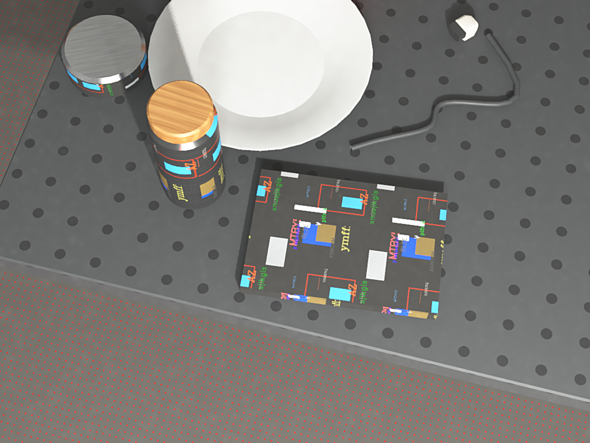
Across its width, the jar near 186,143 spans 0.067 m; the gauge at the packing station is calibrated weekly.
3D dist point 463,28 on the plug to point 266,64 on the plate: 0.237 m
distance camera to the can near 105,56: 1.078 m
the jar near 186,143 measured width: 0.067 m
